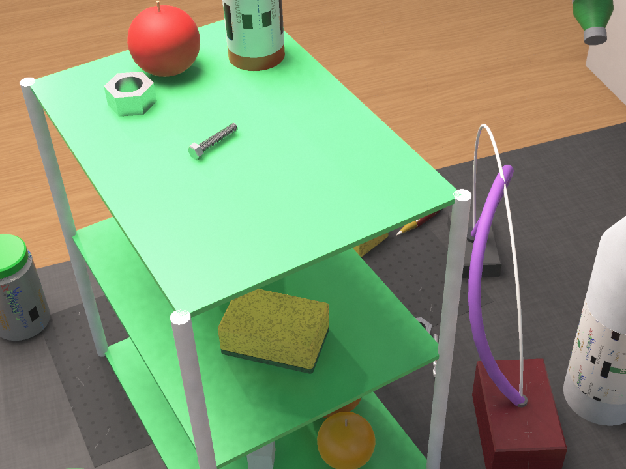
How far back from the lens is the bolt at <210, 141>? 80.2 cm
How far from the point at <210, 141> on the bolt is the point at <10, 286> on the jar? 43.3 cm
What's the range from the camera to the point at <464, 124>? 273.2 cm
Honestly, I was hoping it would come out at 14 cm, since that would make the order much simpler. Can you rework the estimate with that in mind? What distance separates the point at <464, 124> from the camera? 273.2 cm
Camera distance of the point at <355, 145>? 80.7 cm
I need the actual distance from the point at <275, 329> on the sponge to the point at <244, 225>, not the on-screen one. 16.2 cm
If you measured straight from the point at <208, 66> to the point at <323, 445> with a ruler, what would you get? 41.1 cm
